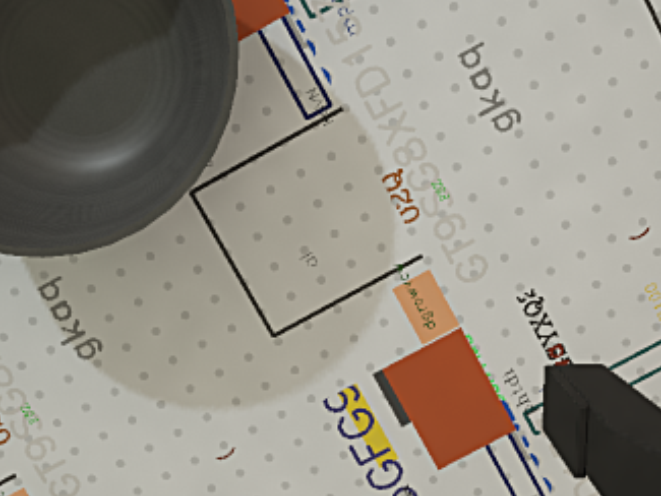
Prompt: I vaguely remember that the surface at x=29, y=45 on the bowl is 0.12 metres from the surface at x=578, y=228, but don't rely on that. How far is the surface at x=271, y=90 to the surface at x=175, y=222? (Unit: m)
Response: 0.064 m or so.

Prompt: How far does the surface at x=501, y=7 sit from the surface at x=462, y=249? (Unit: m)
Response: Somewhere around 0.094 m.

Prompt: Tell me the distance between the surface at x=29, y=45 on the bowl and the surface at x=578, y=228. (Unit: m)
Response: approx 0.223 m

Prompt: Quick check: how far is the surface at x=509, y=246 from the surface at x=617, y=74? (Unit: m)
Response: I get 0.078 m.

